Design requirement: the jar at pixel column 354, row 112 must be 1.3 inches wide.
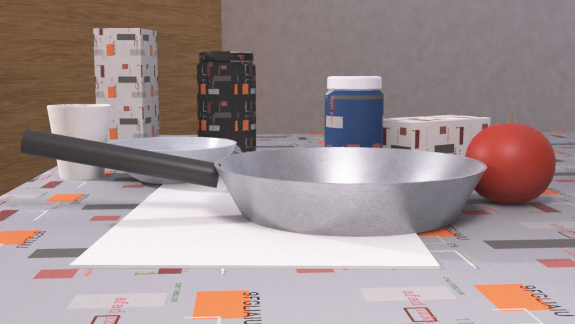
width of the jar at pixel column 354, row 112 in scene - 2.5 inches
